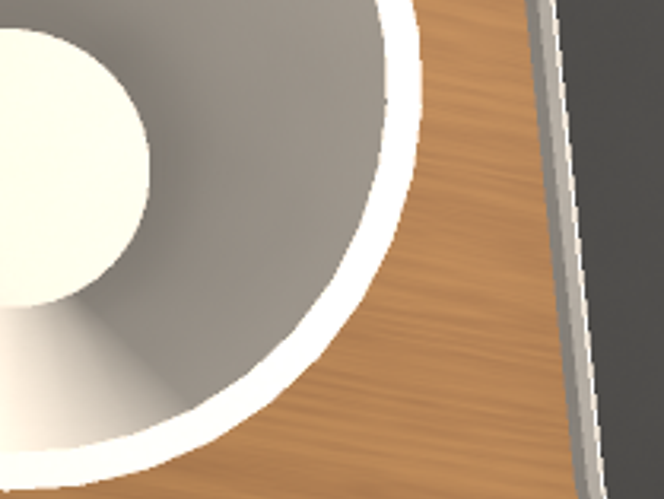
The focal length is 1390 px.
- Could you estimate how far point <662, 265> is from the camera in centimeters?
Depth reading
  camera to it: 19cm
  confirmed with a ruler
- 19cm.
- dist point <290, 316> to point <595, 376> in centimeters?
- 9.3cm.
